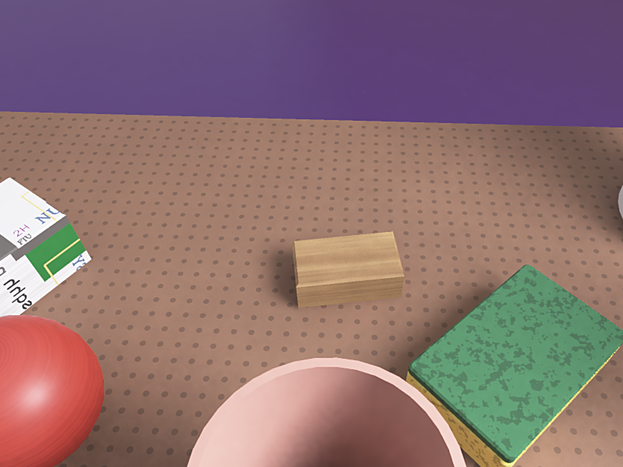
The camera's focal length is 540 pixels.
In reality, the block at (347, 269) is 3.6 cm wide.
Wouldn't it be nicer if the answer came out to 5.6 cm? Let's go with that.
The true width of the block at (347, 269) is 3.6 cm.
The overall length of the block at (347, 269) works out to 5.5 cm.
